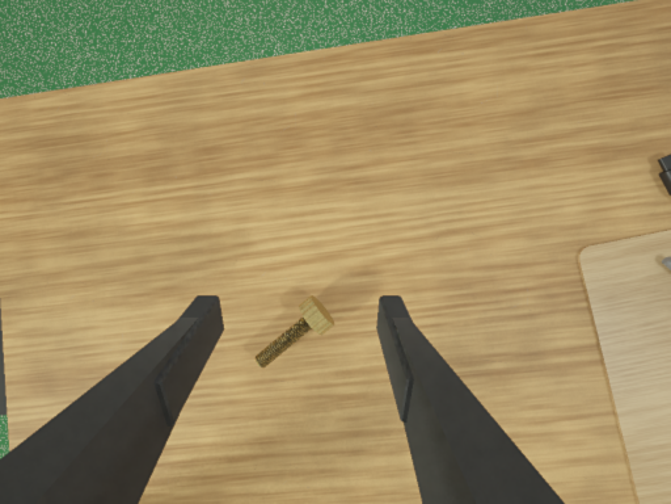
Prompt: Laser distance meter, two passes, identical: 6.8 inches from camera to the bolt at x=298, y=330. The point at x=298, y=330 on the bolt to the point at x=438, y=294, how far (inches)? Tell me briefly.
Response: It comes to 3.8 inches.

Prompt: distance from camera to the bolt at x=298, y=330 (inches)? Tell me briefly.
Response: According to the information above, 6.8 inches.

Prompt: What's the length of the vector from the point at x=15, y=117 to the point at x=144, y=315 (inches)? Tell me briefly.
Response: Straight line: 7.1 inches.

